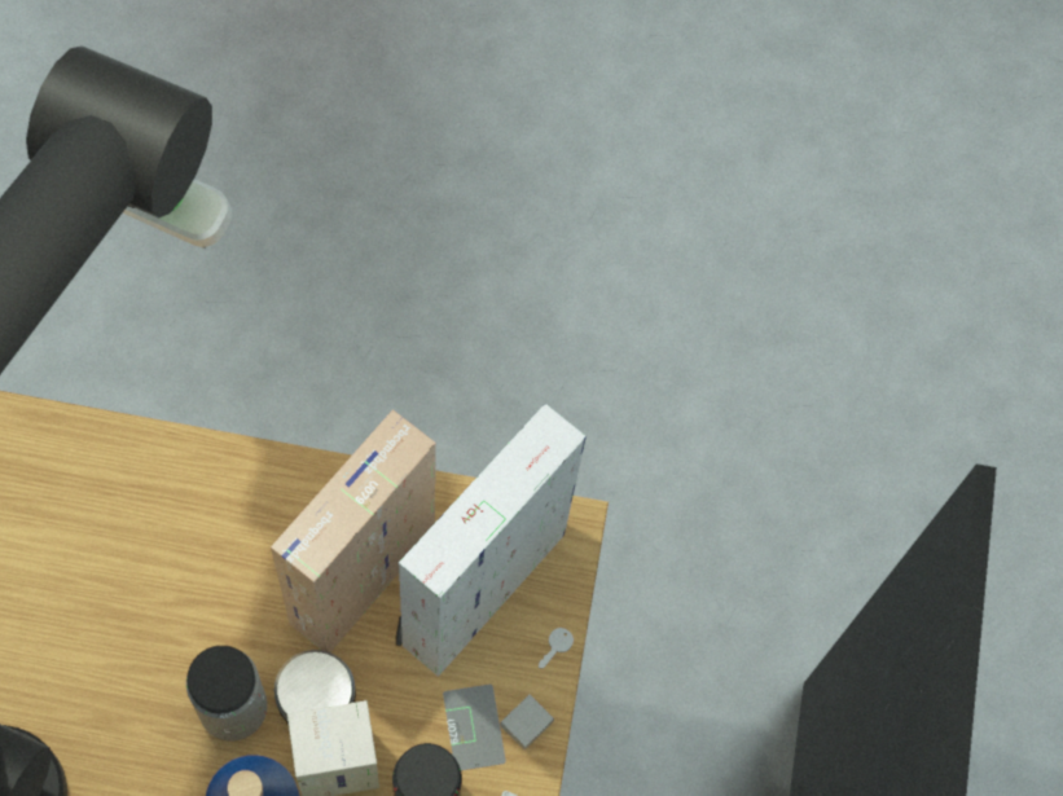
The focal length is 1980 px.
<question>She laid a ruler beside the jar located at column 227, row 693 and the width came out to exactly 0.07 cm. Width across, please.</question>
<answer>It looks closer to 0.07m, so I'd double-check that 0.07 cm.</answer>
